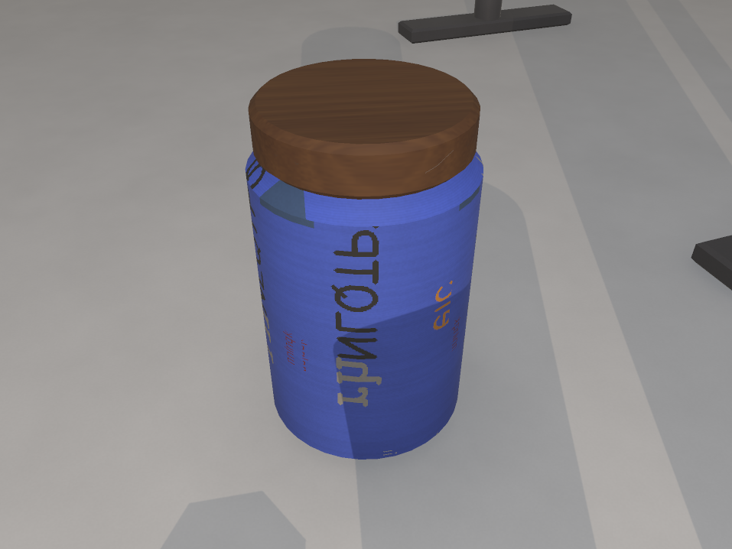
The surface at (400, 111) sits 17.2 cm from the camera.
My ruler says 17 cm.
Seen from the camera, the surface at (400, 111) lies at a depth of 17 cm.
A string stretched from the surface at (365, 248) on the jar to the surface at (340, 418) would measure 6.5 cm.
